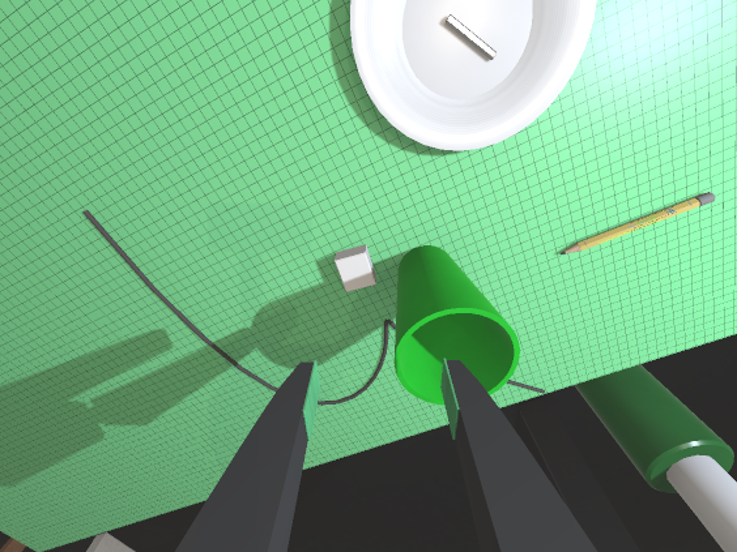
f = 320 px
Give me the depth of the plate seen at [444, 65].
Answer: Along the camera's viewing axis, the plate seen at [444, 65] is 20 cm out.
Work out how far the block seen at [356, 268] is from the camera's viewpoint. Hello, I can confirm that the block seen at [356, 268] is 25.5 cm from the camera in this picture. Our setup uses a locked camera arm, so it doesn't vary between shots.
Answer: The distance between the lens and the block seen at [356, 268] is 25.5 cm.
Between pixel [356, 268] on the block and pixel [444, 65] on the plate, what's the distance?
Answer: Measured in 3D, the distance from pixel [356, 268] on the block to pixel [444, 65] on the plate is 15.2 cm.
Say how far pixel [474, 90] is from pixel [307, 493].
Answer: The direct distance between pixel [474, 90] and pixel [307, 493] works out to 228 cm.
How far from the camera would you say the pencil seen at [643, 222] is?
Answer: The camera depth at the pencil seen at [643, 222] is 24.7 cm.
